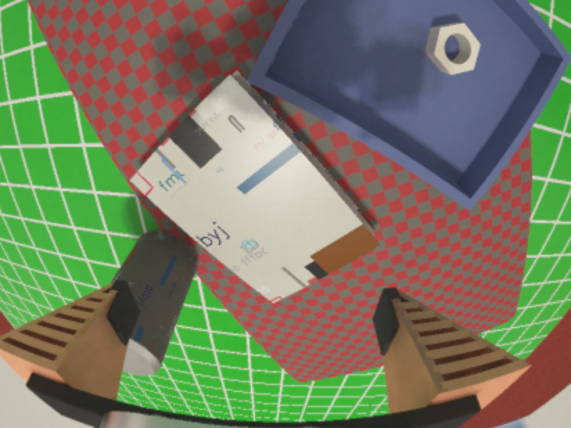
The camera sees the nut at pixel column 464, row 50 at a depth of 15.9cm.
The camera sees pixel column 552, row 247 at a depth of 26.7cm.
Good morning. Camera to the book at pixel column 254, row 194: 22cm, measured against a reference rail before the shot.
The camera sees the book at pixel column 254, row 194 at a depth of 22cm.
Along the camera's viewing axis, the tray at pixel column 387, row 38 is 17cm out.
